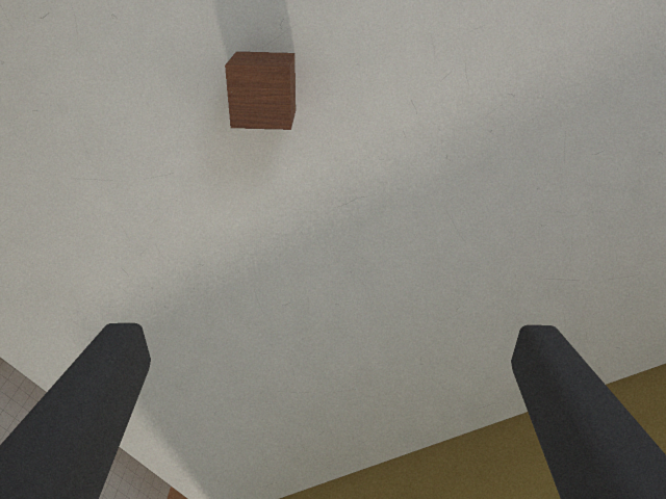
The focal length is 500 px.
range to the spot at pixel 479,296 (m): 0.45
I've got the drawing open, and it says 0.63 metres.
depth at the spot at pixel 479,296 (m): 0.63
